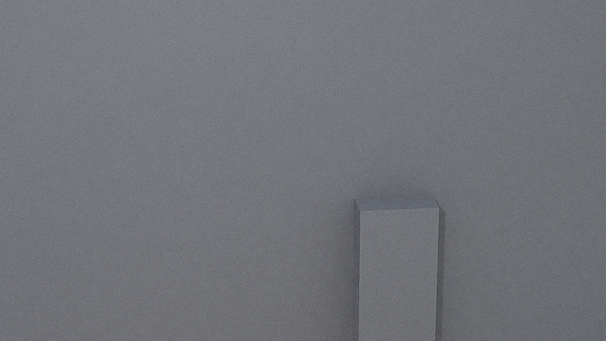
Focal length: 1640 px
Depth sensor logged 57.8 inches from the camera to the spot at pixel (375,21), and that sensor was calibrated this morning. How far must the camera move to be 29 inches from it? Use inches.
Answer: 28.8 inches
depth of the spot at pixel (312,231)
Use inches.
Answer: around 60 inches
